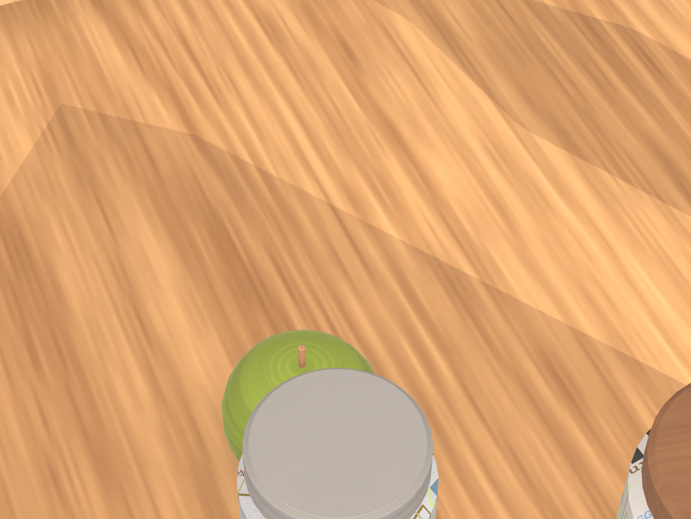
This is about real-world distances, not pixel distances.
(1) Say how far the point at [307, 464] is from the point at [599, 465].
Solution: 17.7cm
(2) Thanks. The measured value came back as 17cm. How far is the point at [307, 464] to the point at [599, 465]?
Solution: 17cm
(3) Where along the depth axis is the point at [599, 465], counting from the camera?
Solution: 56.4cm
